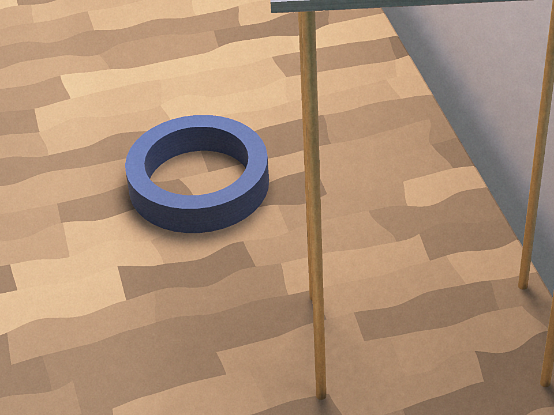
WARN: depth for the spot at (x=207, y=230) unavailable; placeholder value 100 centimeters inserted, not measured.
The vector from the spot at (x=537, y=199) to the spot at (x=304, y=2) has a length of 28.1 centimeters.
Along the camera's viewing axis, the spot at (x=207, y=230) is 93 centimeters out.
